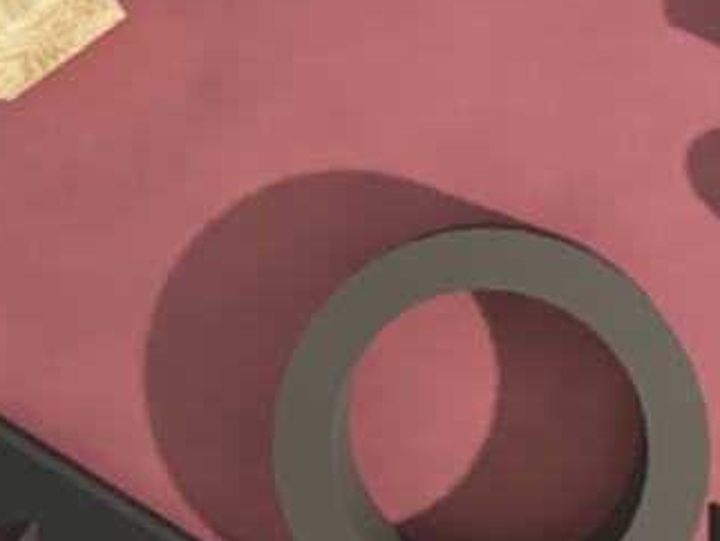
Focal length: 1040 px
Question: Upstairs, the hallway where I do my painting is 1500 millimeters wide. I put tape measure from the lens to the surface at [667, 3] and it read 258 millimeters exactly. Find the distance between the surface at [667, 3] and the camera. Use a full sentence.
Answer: The distance from the camera to the surface at [667, 3] is 258 millimeters.

